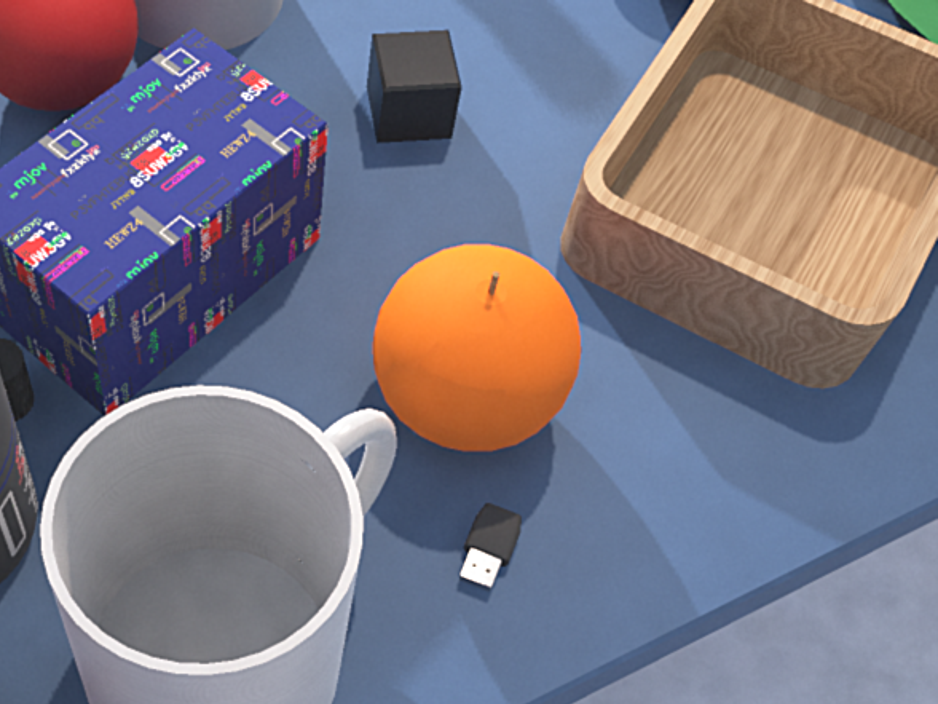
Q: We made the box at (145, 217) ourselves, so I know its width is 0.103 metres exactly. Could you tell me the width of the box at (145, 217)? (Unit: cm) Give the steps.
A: Physical size ≈ 10.3 cm (your figure)
No estimate is needed, so the answer is 10.3 cm.
